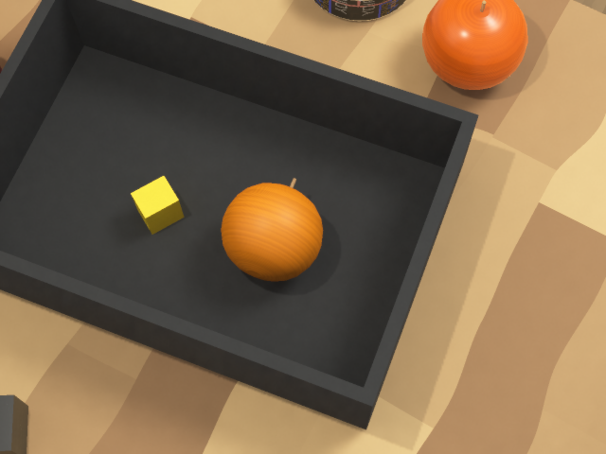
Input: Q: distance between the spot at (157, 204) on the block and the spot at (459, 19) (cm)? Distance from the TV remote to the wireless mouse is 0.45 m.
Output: approximately 23.8 centimeters
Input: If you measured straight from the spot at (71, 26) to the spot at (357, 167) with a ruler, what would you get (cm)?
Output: approximately 22.6 centimeters
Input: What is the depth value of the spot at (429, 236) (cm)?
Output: approximately 61.6 centimeters
